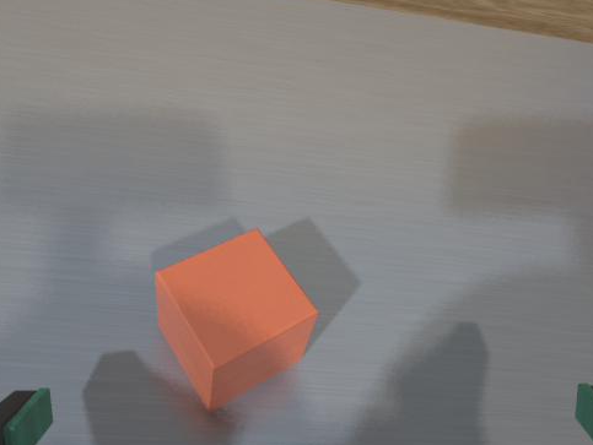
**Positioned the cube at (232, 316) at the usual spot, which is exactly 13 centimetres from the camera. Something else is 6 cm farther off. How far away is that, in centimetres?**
19 cm

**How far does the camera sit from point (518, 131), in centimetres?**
22.9 cm

